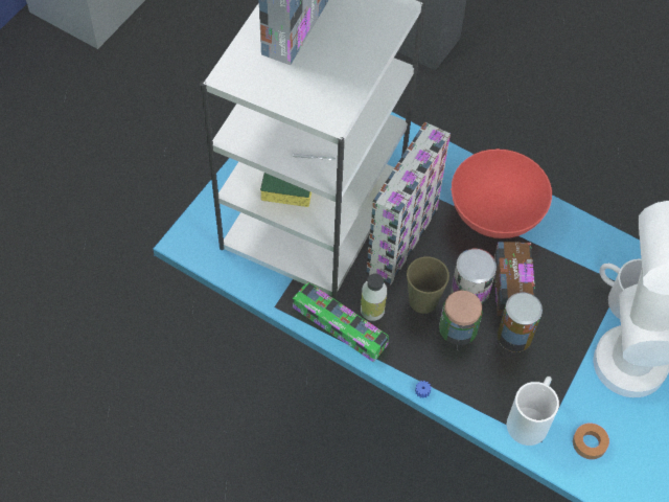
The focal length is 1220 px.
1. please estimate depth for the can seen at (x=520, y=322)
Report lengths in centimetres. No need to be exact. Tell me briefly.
About 220 centimetres from the camera.
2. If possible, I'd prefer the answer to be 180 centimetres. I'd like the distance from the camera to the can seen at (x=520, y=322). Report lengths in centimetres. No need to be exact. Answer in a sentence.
The can seen at (x=520, y=322) sits about 220 centimetres away.
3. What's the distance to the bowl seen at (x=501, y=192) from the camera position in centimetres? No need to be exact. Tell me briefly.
Around 248 centimetres.
